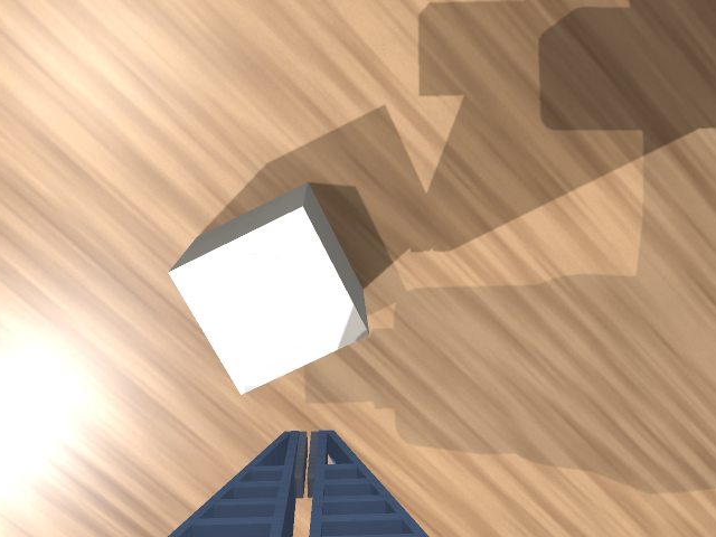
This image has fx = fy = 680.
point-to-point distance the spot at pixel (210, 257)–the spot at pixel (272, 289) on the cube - 1.8 centimeters
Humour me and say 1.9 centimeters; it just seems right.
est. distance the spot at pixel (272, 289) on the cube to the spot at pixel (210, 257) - 1.8 centimeters
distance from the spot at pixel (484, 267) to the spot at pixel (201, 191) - 9.6 centimeters
